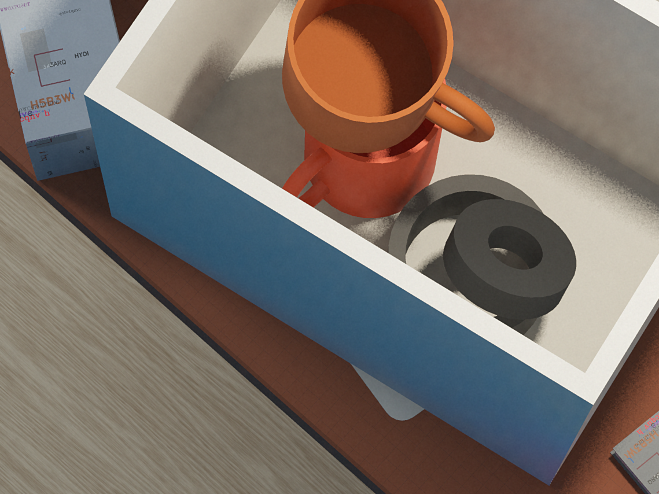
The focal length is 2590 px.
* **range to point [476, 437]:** 1.5 m.
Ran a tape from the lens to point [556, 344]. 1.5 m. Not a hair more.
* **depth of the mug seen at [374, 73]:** 1.4 m.
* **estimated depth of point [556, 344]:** 1.5 m.
